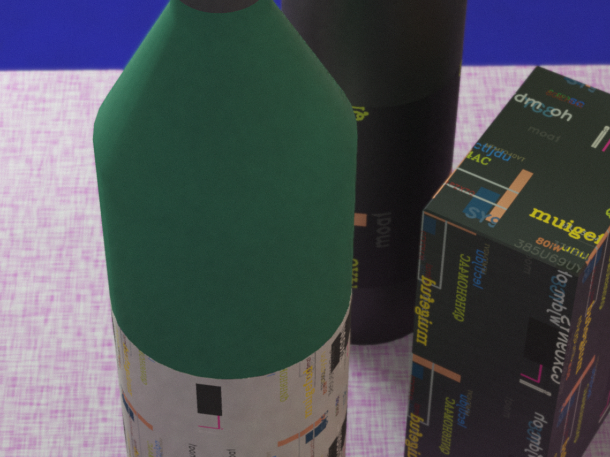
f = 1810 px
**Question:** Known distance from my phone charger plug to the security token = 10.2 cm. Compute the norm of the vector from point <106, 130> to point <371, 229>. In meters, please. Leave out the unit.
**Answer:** 0.218

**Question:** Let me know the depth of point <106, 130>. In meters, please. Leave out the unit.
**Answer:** 0.589

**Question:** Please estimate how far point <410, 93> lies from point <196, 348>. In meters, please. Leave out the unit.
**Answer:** 0.167

